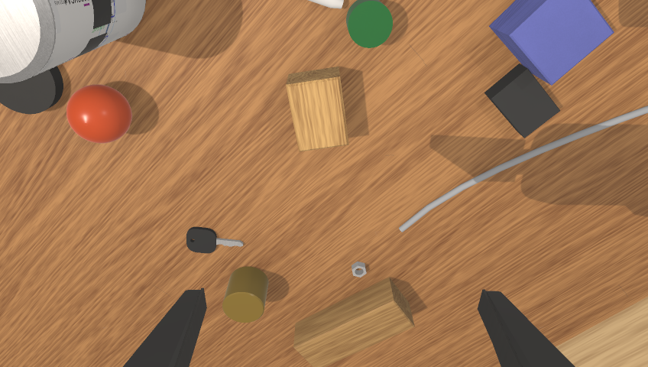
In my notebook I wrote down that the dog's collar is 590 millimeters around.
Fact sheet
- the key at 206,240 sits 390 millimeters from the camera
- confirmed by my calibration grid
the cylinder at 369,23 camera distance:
280 millimeters
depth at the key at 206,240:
390 millimeters
